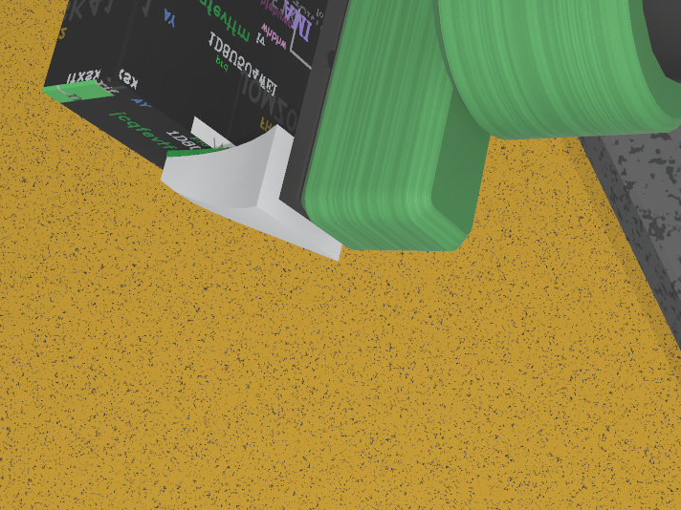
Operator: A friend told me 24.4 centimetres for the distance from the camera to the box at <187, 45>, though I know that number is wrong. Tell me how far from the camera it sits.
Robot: Around 31.3 centimetres.
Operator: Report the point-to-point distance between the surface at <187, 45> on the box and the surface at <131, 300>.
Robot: My estimate is 81.2 centimetres.
